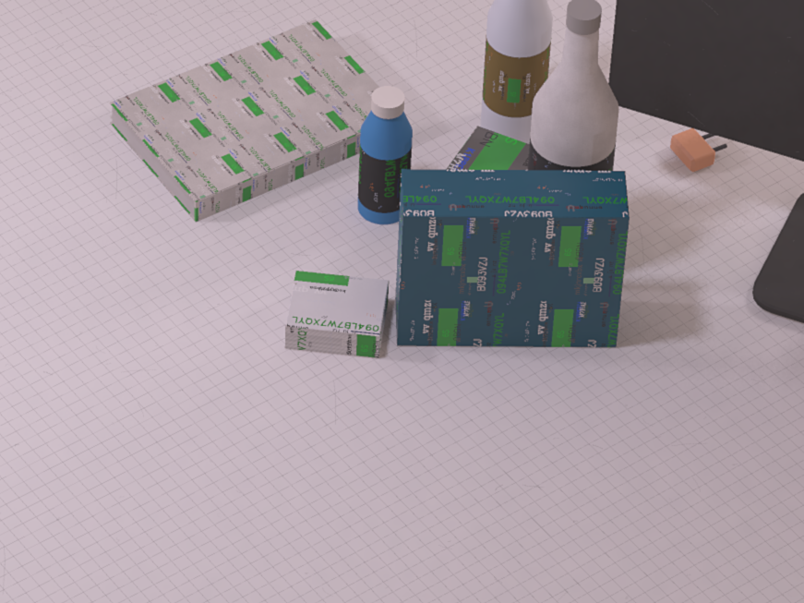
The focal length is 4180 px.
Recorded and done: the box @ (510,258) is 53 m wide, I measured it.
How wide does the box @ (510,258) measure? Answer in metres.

I think there's been a mix-up: it looks like 0.2 m, not 53 m.

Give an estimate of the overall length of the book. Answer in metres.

Around 0.23 m long.

